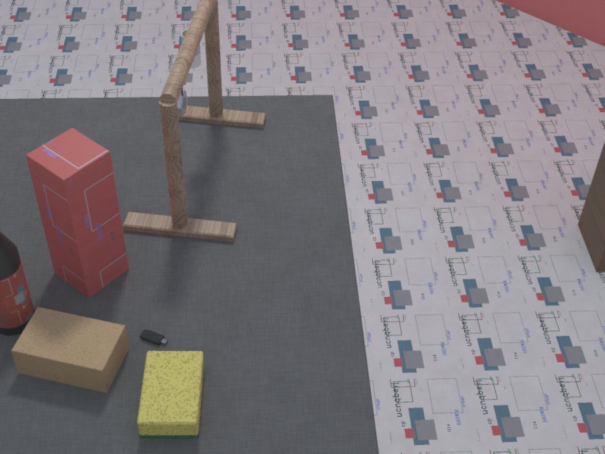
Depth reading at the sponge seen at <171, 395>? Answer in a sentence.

The camera sees the sponge seen at <171, 395> at a depth of 105.9 centimeters.

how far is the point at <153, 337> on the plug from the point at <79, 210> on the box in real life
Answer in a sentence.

Between the point at <79, 210> on the box and the point at <153, 337> on the plug, the distance is 18.7 centimeters.

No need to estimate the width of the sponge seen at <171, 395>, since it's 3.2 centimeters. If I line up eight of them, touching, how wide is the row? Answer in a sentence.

Going by the figure you gave, it's 25.6 centimeters.

